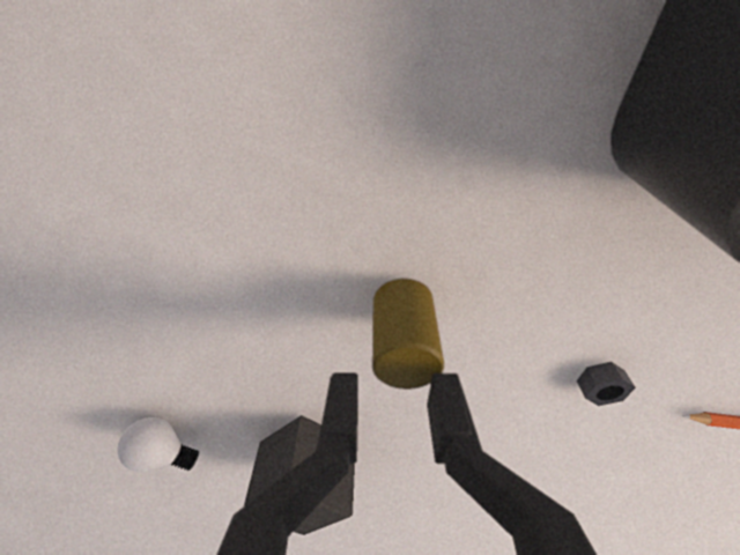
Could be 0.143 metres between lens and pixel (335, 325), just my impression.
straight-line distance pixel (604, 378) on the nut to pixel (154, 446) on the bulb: 0.226 metres.
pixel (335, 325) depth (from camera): 0.162 metres.
